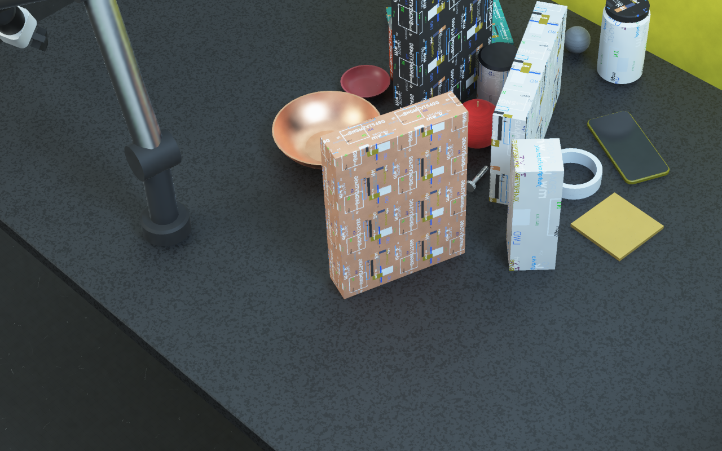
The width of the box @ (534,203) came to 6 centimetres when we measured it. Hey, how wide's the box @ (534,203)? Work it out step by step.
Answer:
Physical size = 6.0 cm (as stated)
Answer: 6.0 cm
